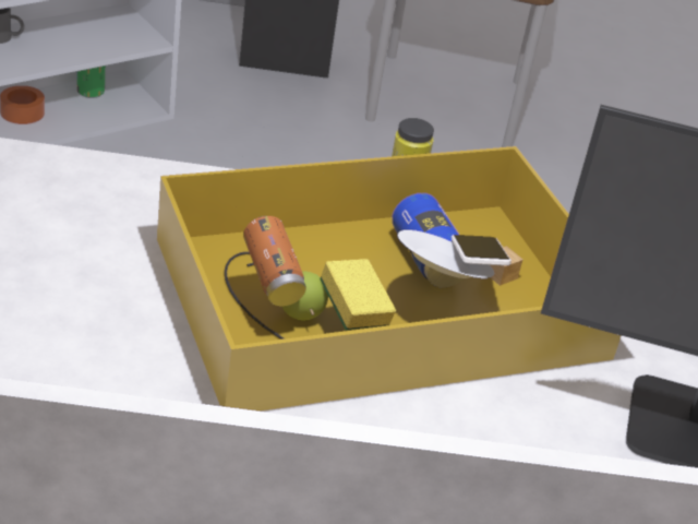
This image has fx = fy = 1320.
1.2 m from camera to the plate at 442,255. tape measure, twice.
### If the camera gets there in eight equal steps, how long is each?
0.15 m.

